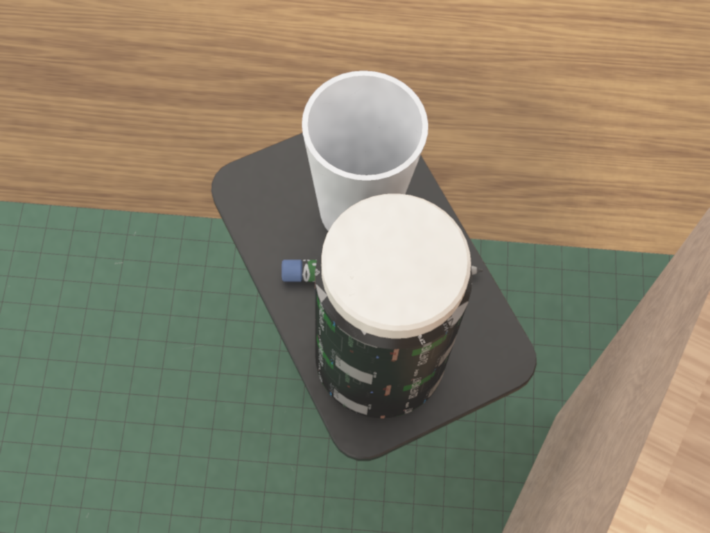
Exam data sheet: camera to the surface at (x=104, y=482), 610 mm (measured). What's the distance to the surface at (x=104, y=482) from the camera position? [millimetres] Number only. 610
